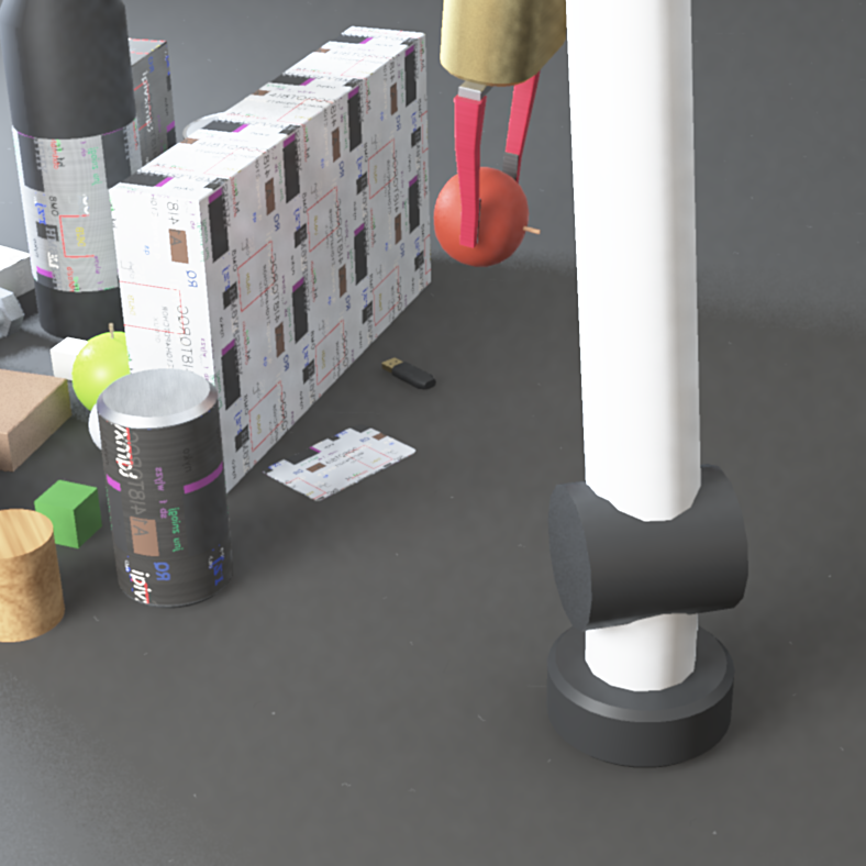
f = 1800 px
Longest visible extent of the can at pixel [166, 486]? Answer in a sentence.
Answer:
The overall length of the can at pixel [166, 486] works out to 13.4 cm.
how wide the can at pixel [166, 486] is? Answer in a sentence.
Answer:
The width across the can at pixel [166, 486] works out to 6.4 cm.
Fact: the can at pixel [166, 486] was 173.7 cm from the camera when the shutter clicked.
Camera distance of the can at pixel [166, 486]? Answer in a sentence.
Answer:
The z-distance from the camera to the can at pixel [166, 486] is 173.7 cm.
